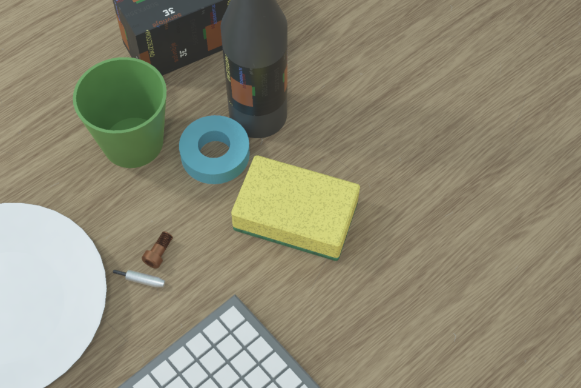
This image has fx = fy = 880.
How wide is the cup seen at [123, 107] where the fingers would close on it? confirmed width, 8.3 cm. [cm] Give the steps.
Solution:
Real size ~ 8.3 cm (your figure)
There's nothing to calculate: the width is 8.3 cm.
